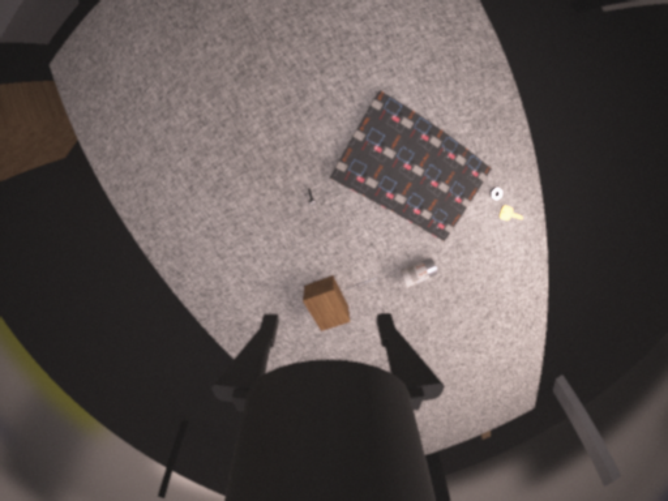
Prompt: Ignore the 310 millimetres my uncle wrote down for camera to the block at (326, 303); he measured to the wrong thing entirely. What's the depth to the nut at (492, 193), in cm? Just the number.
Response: 42.4

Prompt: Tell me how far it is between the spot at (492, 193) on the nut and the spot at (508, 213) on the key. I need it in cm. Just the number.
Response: 6.1

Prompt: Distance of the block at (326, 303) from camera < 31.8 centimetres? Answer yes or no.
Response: no

